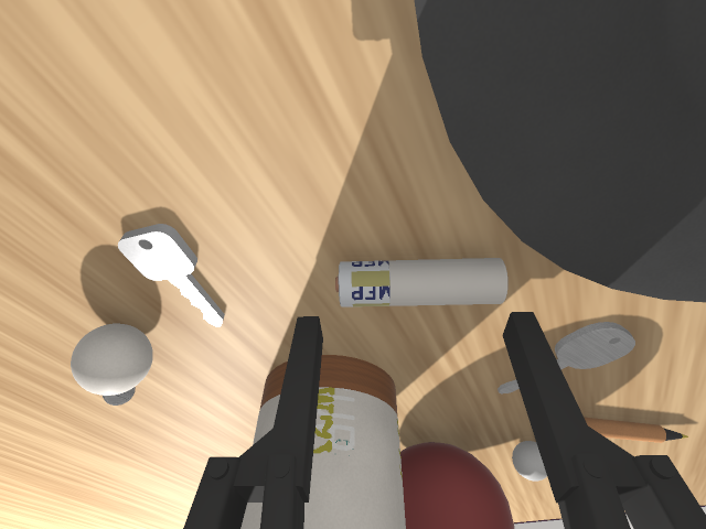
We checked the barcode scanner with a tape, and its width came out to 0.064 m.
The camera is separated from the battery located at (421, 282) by 0.115 m.
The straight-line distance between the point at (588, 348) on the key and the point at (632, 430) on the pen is 0.083 m.
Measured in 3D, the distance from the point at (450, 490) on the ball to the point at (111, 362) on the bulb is 0.153 m.
